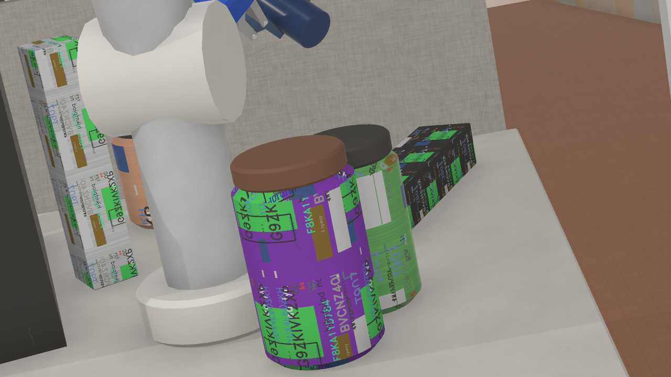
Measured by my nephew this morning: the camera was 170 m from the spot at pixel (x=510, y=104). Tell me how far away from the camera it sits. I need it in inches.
170 m can't be right. It looks like about 167.1 inches.
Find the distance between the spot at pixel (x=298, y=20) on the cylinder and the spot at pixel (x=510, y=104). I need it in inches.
118.7 inches.
